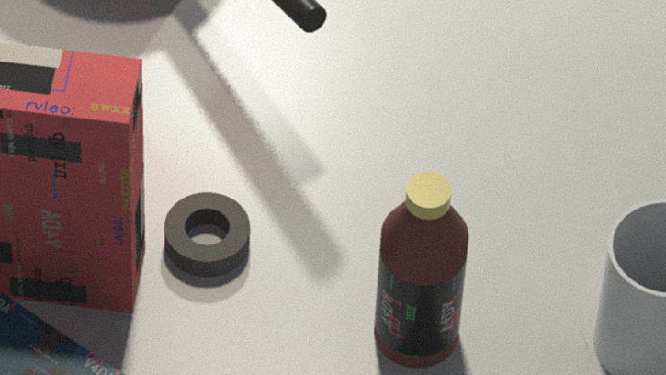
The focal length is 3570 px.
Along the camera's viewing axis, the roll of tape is 8.3 ft out.
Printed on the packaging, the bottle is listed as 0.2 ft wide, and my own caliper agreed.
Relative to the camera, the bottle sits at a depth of 8.2 ft.
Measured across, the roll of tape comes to 0.2 ft.
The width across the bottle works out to 0.2 ft.
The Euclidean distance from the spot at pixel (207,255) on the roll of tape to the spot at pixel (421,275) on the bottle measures 0.6 ft.
